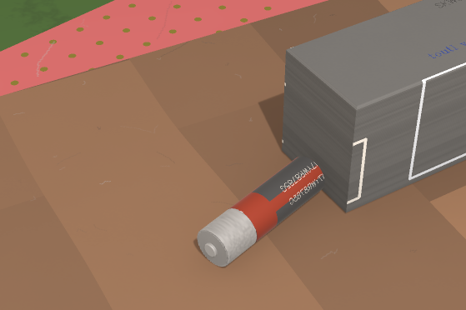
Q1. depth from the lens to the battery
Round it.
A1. 33 cm

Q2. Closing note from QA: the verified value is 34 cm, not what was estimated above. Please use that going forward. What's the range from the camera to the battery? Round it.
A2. 34 cm

